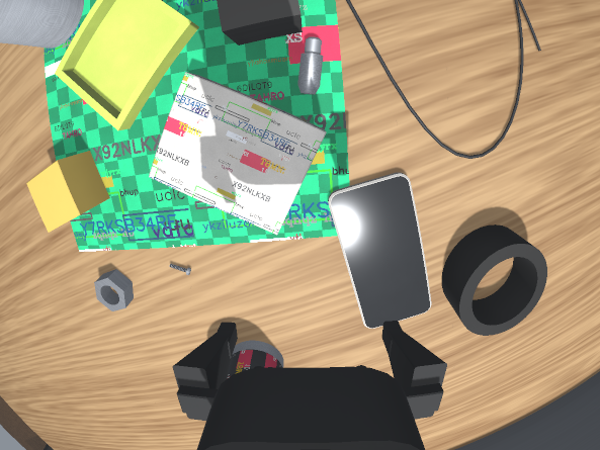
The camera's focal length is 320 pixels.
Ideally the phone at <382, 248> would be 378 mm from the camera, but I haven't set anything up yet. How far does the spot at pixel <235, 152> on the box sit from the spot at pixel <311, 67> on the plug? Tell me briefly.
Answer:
~86 mm
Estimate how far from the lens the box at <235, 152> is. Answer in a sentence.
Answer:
That's 232 mm.
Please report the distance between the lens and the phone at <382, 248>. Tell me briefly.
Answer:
284 mm, roughly.
